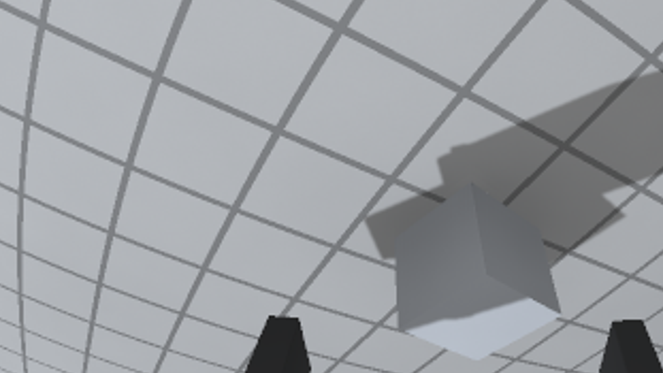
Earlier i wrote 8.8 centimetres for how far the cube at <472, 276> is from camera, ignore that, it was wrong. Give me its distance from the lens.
~12 centimetres.
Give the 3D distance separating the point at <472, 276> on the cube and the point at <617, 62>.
~5.8 centimetres.
